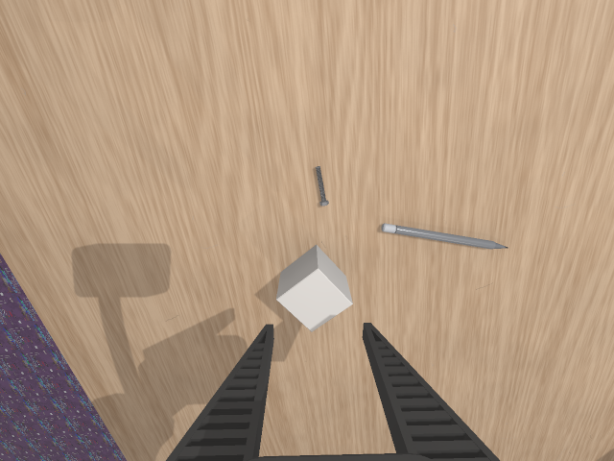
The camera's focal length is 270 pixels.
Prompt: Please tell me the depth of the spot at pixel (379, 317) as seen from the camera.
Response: 27cm

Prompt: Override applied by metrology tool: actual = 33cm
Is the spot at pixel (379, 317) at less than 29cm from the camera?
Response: No

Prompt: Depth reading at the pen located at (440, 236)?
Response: 28cm

